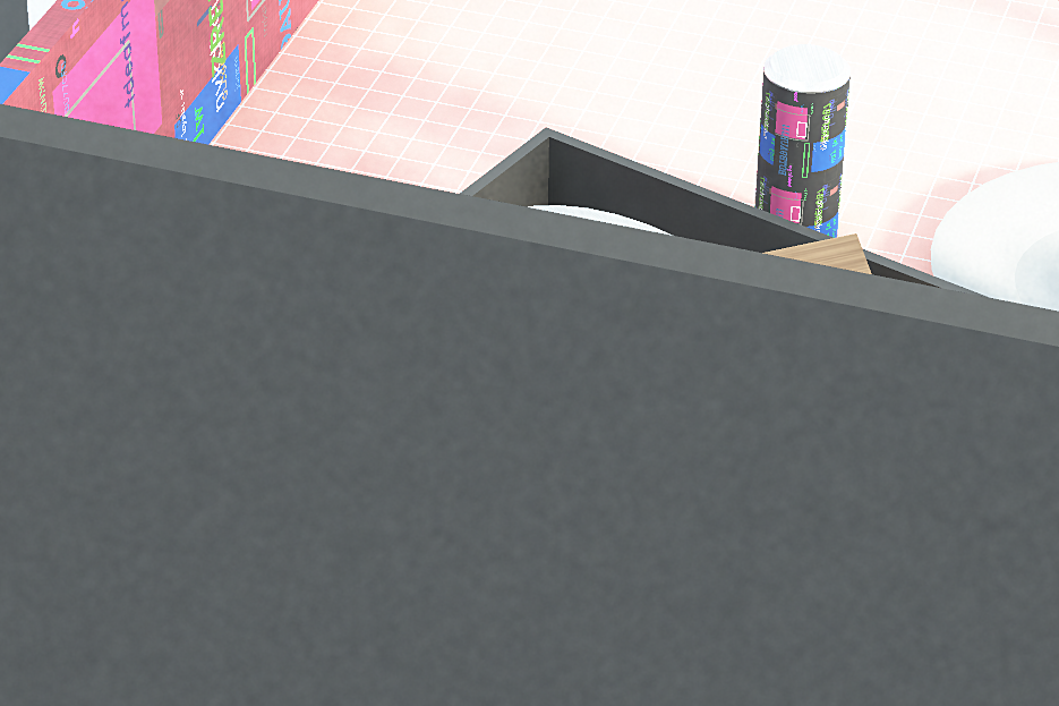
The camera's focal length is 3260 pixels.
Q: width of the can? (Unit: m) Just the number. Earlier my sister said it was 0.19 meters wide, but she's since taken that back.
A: 0.05
